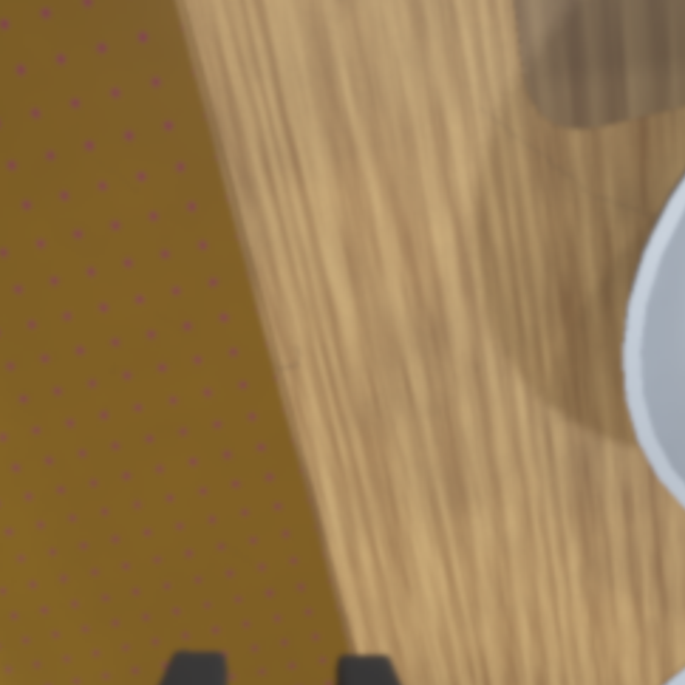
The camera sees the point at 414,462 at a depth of 22.1 cm.
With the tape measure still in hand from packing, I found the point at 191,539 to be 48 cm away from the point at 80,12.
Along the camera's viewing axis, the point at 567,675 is 24.5 cm out.
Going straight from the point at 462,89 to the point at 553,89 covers 1.7 cm.
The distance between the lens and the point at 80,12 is 74.8 cm.
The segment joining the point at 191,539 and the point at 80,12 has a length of 48 cm.
